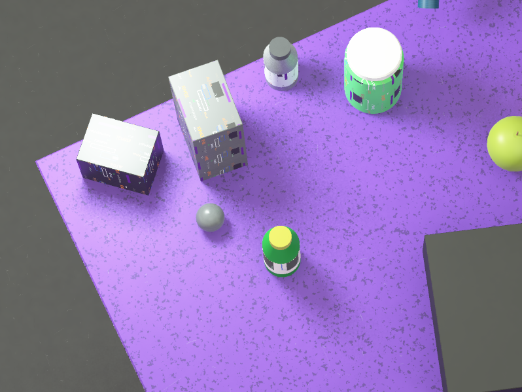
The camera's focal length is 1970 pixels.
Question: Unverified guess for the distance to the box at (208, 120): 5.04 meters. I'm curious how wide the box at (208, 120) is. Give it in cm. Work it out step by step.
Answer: Distance ≈ 262.6 cm
Edge pixels: (182, 130), (236, 110)
Span in pixels = √((236 - 182)² + (130 - 110)²) = 58 px
Actual span = distance × span in pixels / focal length = 262.6 × 58 / 1970 = 7.7 cm
